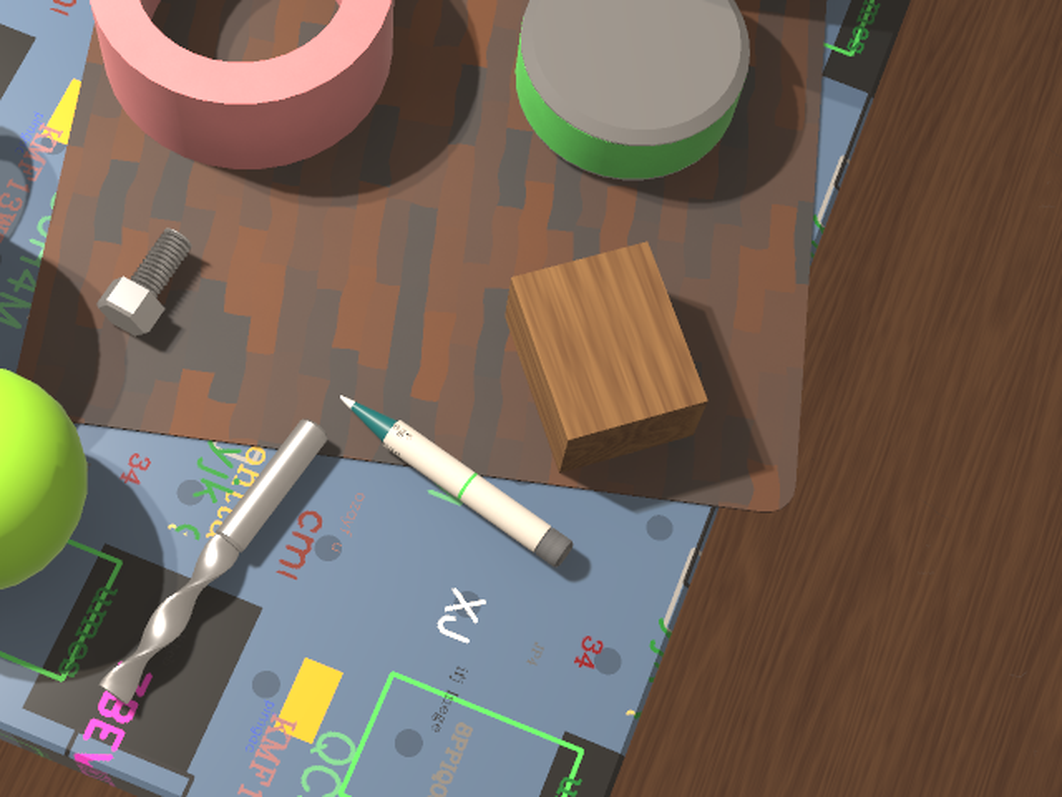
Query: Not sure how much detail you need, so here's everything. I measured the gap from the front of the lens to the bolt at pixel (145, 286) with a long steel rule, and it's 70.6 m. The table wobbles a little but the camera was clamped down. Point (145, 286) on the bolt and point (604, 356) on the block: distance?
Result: 16.4 cm
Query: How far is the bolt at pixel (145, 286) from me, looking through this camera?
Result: It looks closer to 70.6 cm, so I'd double-check that 70.6 m.
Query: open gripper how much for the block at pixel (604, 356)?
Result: 5.6 cm
